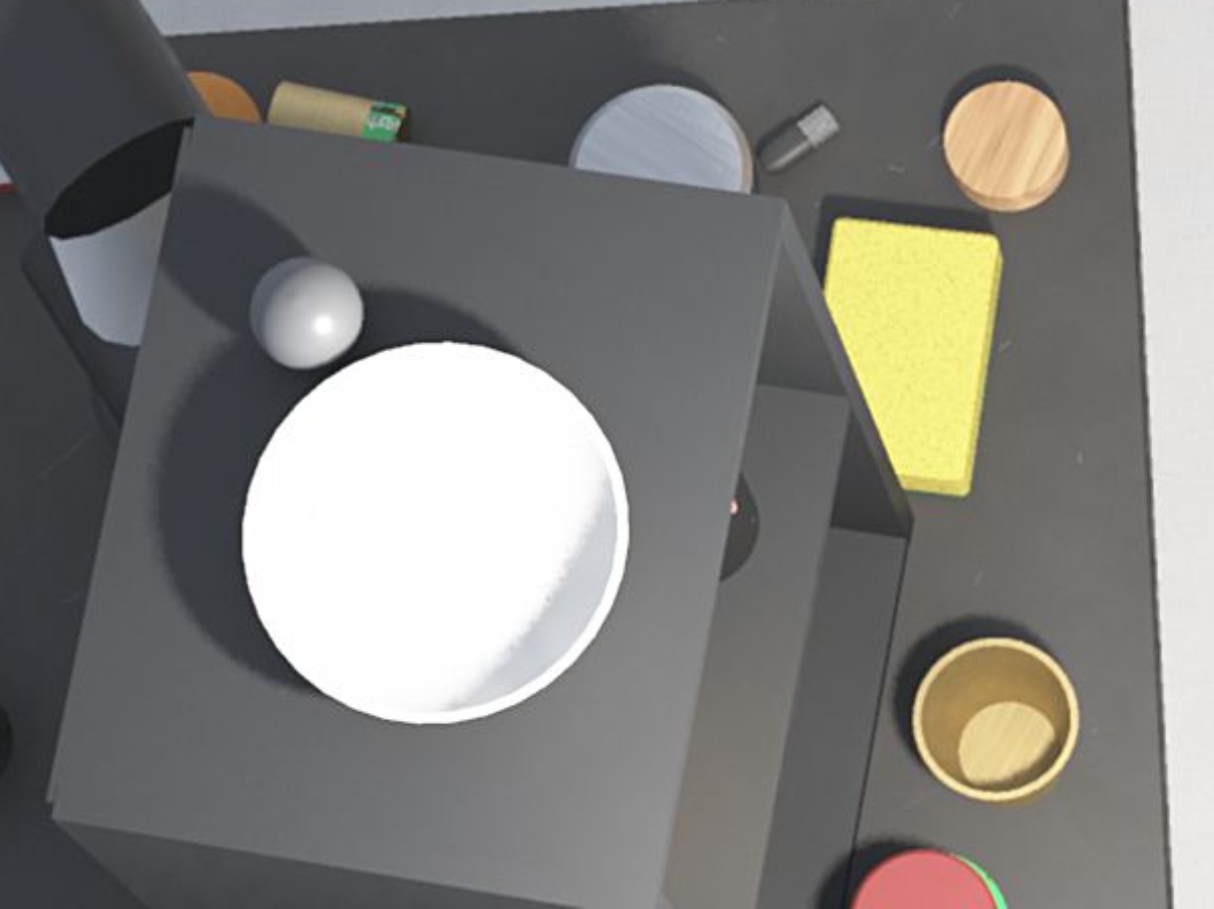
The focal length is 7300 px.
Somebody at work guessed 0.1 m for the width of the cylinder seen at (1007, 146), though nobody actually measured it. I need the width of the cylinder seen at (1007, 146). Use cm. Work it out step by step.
Distance ~ 331.1 cm
Opposite edges: (949, 165), (1064, 127)
Apparent size = sqrt((1064 - 949)**2 + (165 - 127)**2) = 121 px
Actual size = distance * apparent size / focal length = 331.1 * 121 / 7300 = 5.5 cm
